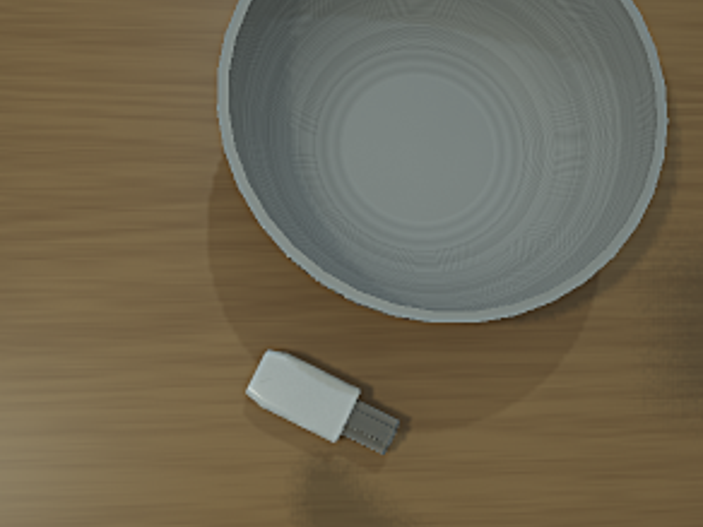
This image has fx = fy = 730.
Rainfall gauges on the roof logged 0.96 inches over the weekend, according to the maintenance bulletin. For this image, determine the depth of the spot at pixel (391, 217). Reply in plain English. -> The spot at pixel (391, 217) sits 9.4 inches from the camera.
